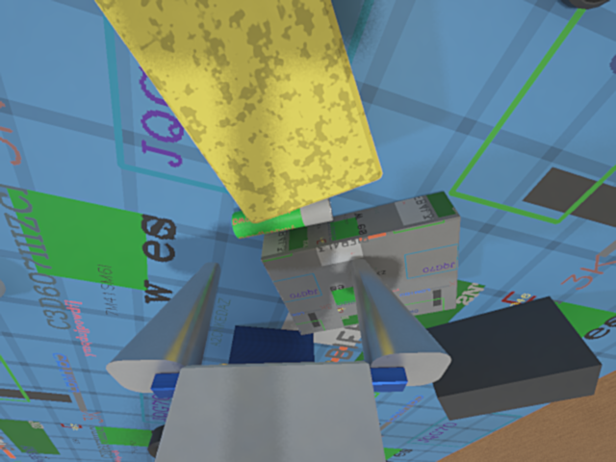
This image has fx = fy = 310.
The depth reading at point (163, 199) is 16 centimeters.
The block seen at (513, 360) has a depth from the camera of 20 centimeters.
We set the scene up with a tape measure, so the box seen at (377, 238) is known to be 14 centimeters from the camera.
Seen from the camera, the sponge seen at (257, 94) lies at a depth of 9 centimeters.
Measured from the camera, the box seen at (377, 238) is 14 centimeters away.
